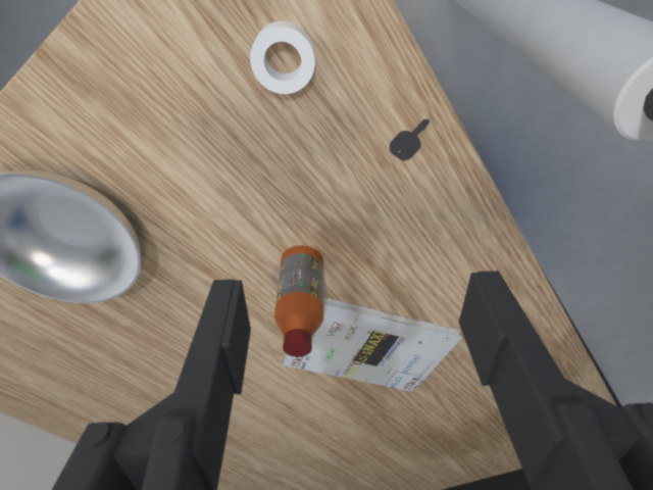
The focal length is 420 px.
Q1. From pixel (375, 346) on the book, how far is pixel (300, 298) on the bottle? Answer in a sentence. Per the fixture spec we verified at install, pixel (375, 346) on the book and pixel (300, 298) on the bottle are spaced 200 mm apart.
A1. The 3D distance between pixel (375, 346) on the book and pixel (300, 298) on the bottle comes to 200 mm.

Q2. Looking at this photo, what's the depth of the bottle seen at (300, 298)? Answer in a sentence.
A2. The scene depth at the bottle seen at (300, 298) is 394 mm.

